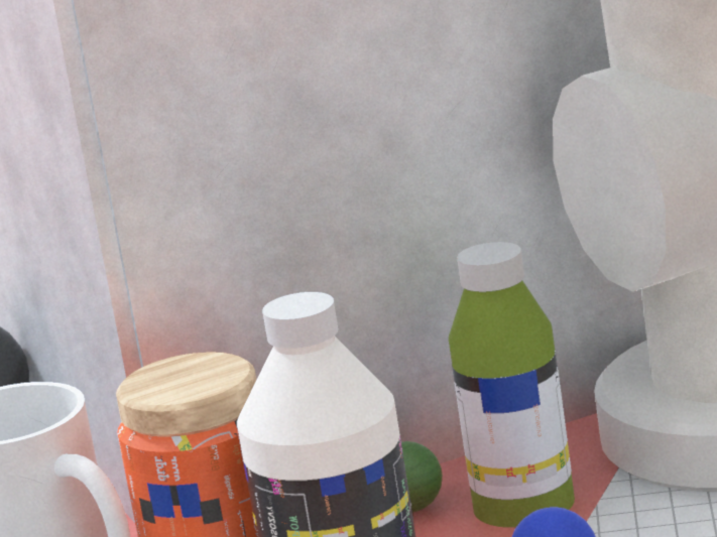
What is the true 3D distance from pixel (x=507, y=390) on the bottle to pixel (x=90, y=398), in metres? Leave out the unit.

0.233

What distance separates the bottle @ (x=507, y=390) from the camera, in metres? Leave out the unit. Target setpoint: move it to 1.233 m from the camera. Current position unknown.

1.146

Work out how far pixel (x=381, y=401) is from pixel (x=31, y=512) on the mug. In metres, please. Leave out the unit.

0.181

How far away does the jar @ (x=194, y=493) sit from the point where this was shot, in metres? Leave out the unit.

1.081

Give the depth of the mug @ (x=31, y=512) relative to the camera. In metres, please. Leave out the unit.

1.115

